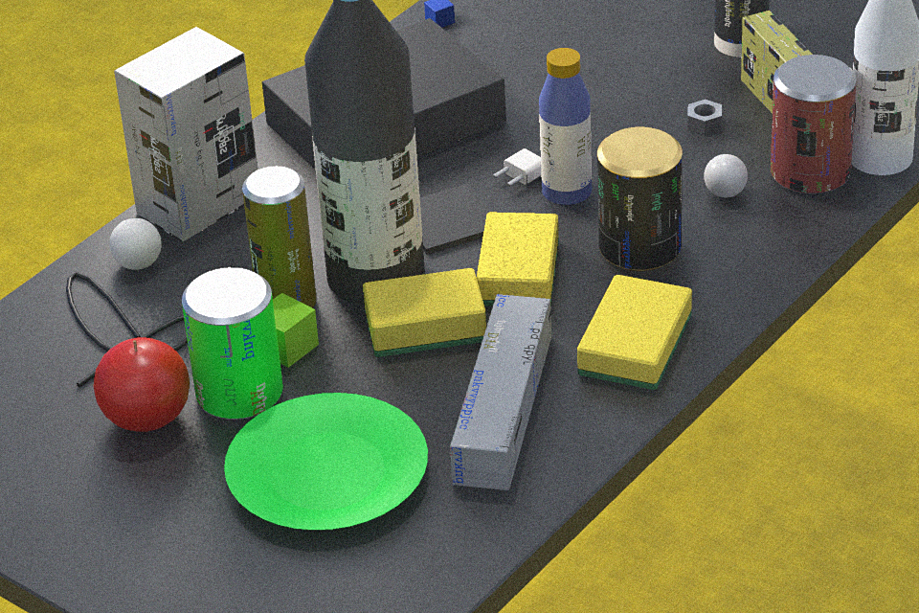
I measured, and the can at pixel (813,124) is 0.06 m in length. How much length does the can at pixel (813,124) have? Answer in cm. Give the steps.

Real span = 6.0 cm (from the question)
So the length is 6.0 cm.
